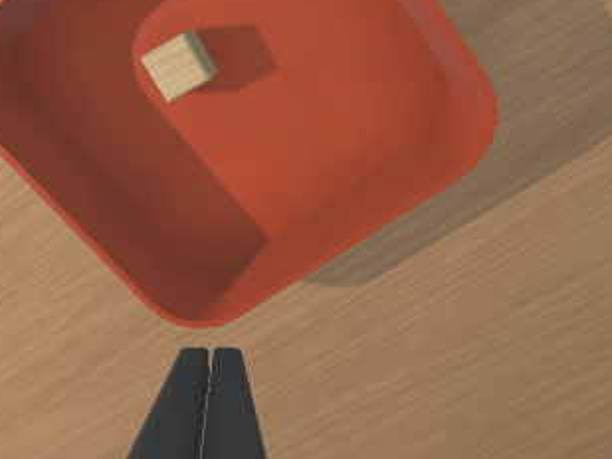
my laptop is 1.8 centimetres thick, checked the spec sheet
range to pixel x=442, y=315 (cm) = 32.4
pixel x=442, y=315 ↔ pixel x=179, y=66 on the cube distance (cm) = 22.3
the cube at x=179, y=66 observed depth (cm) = 21.4
